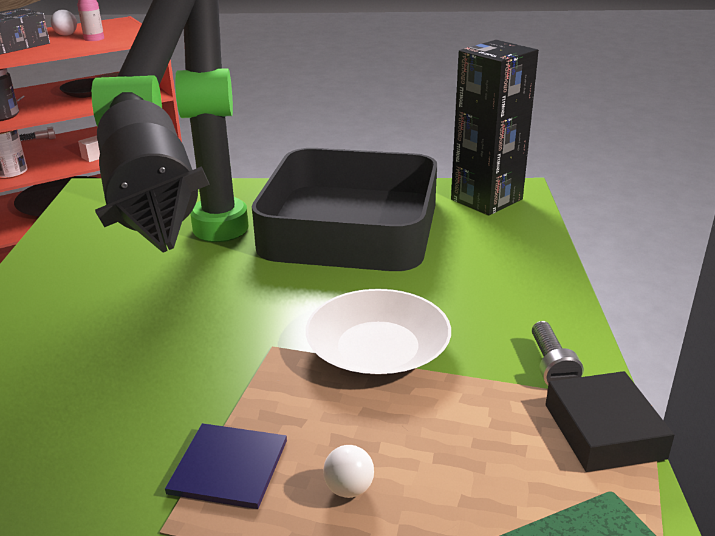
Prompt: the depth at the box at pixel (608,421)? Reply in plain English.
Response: Roughly 647 mm.

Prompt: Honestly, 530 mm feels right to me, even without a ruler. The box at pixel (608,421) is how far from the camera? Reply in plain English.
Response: About 647 mm.

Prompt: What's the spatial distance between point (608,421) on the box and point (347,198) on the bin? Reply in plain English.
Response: approx 544 mm

